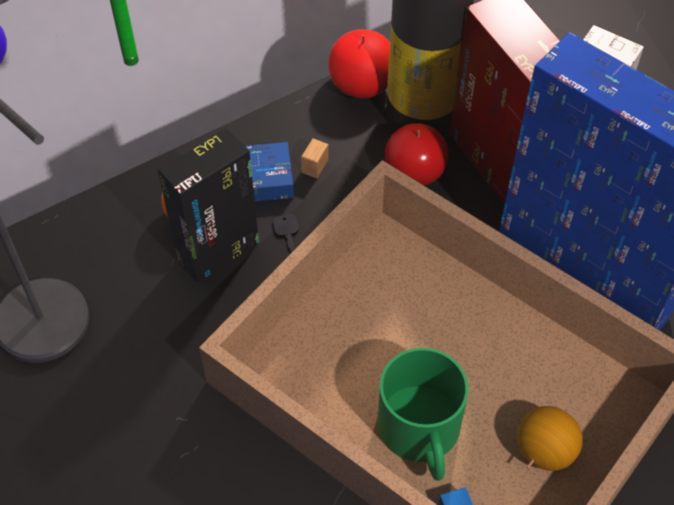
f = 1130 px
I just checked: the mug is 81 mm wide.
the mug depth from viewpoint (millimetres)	1144
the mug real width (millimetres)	81
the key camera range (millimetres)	1266
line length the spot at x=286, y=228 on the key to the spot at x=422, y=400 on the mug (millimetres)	258
